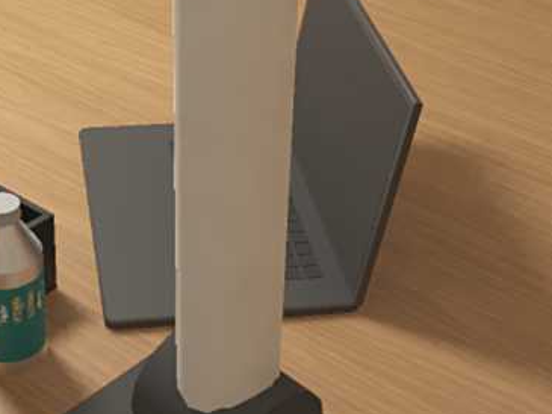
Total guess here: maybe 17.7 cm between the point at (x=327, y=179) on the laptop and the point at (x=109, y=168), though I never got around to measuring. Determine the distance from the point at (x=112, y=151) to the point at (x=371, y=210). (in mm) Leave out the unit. 350
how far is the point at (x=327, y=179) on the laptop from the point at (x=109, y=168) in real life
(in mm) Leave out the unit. 239
